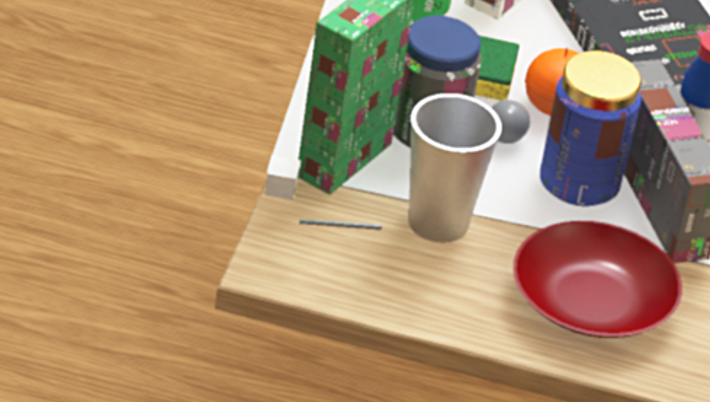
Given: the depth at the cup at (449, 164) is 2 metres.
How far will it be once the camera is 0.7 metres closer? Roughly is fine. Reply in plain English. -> It works out to 1.3 metres.
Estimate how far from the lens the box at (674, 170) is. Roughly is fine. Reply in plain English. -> The camera sees the box at (674, 170) at a depth of 2 metres.
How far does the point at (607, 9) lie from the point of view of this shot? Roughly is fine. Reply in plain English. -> The z-distance from the camera to the point at (607, 9) is 2.3 metres.
